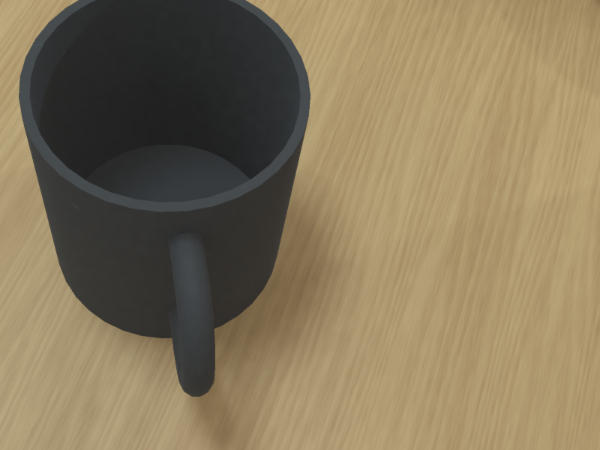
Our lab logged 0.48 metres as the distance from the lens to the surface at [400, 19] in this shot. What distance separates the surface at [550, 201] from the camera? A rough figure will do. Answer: 0.44 metres
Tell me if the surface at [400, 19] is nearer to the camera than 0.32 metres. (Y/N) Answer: N
